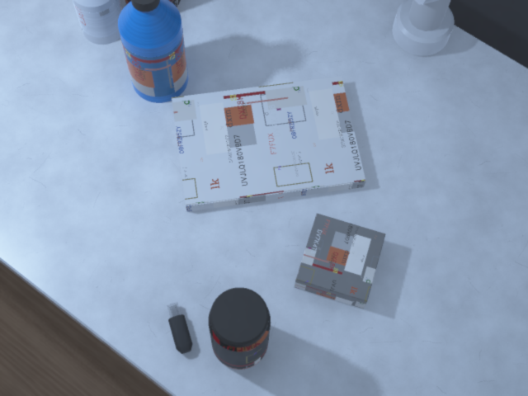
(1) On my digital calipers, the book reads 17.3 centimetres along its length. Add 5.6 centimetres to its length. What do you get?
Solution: 22.9 centimetres.
